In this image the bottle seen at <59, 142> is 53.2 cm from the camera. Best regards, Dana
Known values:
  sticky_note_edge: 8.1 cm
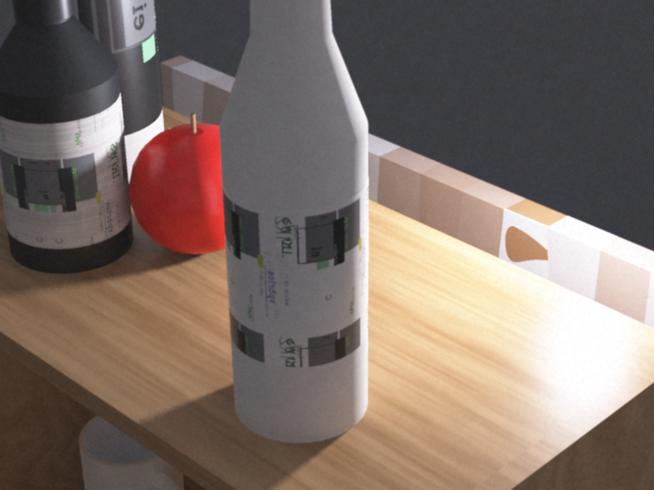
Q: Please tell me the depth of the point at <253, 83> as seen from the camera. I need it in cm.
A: around 41.5 cm
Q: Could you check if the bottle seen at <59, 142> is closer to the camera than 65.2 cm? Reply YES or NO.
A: YES
